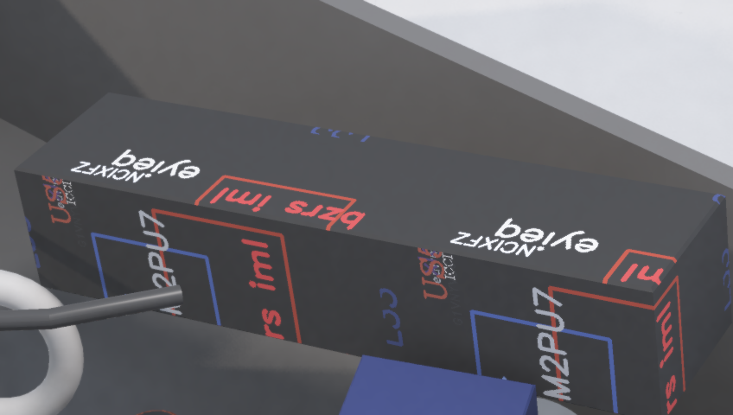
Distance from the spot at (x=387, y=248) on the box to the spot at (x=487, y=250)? About 27 mm.
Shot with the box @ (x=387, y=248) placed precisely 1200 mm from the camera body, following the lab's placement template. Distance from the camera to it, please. 1200 mm.
